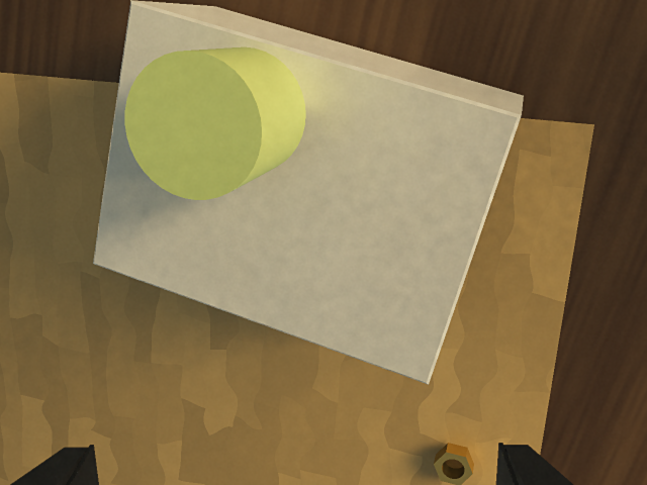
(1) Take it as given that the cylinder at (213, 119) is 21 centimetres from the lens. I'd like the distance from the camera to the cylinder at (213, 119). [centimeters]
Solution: The distance from the camera to the cylinder at (213, 119) is 21 cm.
